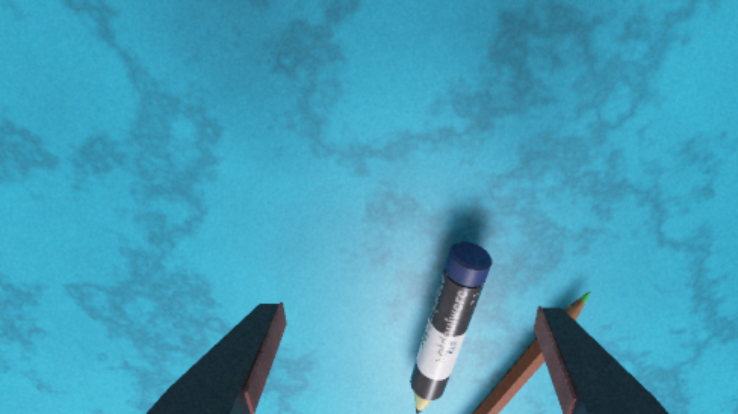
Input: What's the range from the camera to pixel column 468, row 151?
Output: 0.132 metres
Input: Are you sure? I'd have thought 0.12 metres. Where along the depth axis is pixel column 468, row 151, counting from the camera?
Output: 0.132 metres
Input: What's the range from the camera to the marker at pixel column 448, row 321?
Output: 0.152 metres
